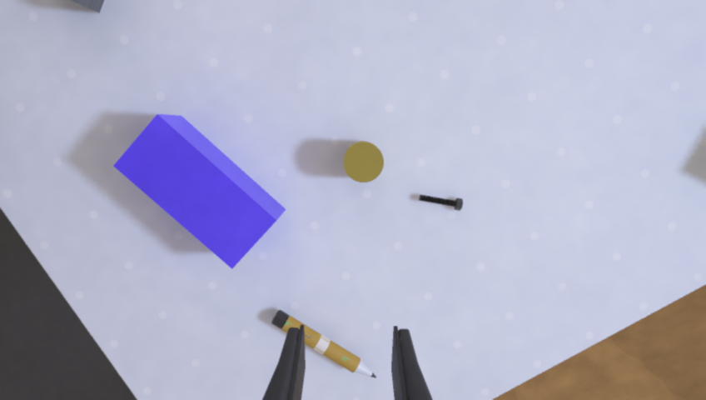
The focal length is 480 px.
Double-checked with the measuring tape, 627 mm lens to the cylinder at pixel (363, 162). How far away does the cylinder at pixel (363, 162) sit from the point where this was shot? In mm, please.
627 mm.

